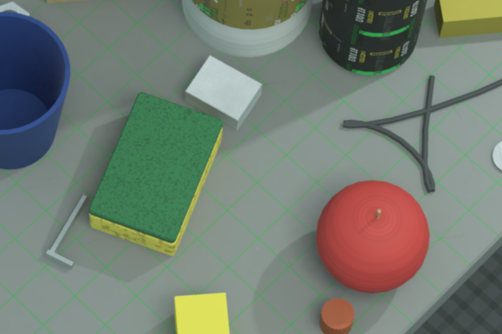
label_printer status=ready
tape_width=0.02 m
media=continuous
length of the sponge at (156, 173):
0.09 m.
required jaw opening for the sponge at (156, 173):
0.06 m.
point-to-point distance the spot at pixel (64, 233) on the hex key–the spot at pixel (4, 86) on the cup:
0.11 m.
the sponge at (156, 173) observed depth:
1.32 m.
